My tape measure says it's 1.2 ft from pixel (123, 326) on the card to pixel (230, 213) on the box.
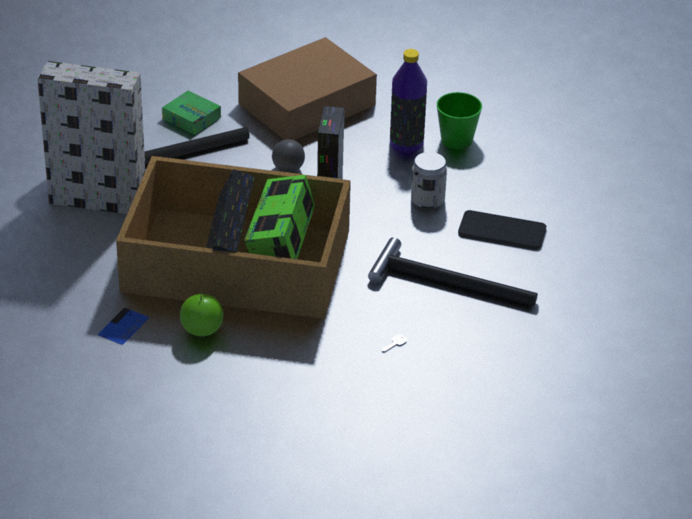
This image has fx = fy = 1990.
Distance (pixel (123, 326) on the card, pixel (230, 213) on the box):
1.2 ft.
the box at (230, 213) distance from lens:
15.4 ft.
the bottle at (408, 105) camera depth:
16.8 ft.
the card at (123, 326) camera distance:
15.3 ft.
